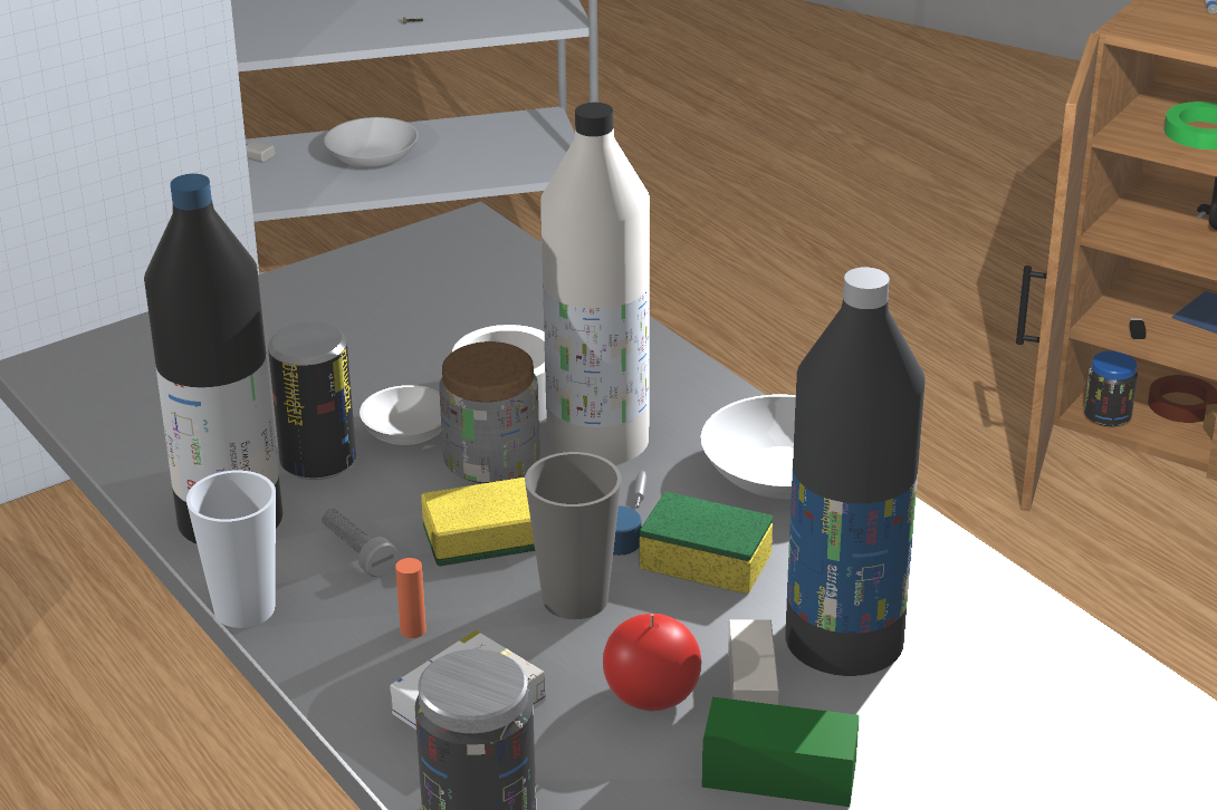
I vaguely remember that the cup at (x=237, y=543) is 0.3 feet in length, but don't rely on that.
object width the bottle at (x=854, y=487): 0.3 feet.
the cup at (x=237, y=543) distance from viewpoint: 5.4 feet.
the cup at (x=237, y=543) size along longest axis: 0.4 feet.
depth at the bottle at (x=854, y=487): 5 feet.
